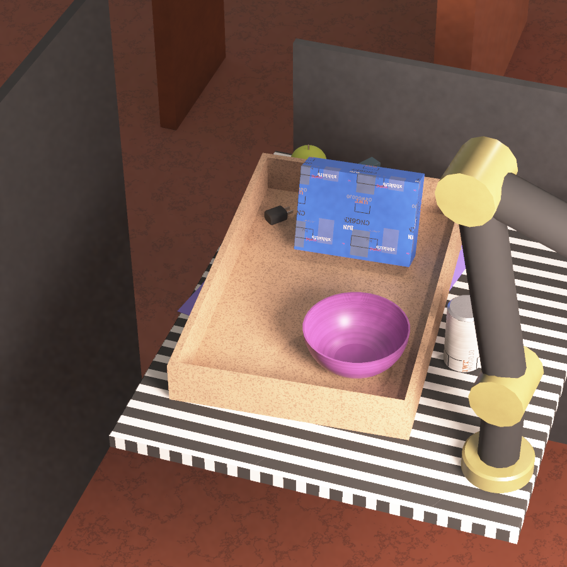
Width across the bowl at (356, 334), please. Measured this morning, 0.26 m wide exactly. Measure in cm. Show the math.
Physical size ≈ 26.0 cm (from the question)
So the width is 26.0 cm.
